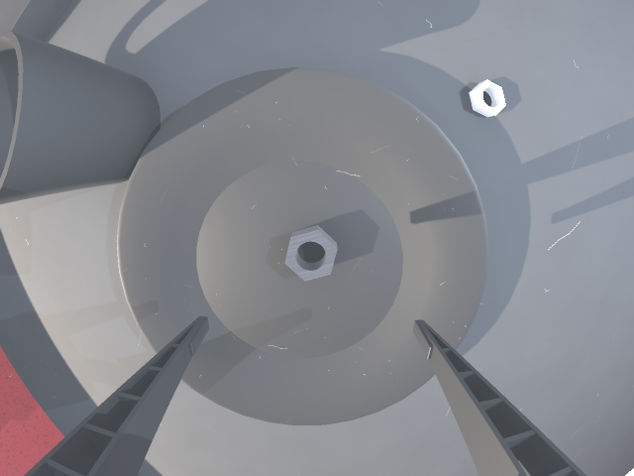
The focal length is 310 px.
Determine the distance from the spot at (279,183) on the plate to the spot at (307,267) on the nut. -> 1.9 in.
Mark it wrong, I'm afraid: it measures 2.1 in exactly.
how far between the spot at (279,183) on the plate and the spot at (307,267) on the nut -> 2.1 in.
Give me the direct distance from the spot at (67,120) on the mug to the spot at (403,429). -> 12.9 in.
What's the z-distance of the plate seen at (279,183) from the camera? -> 7.2 in.
